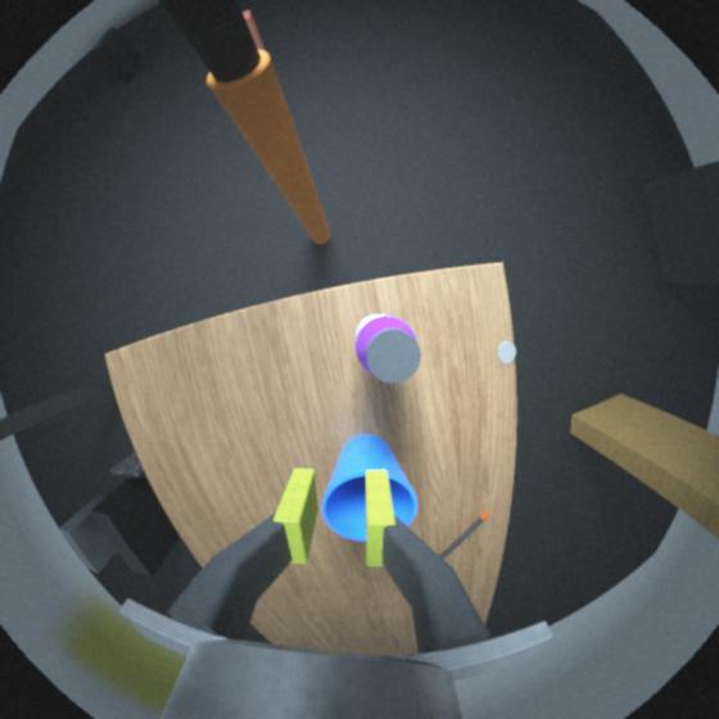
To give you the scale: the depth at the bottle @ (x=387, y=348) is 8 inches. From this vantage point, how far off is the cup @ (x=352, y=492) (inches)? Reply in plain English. It's 14 inches away.
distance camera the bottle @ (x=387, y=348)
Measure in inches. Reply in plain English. 8 inches.
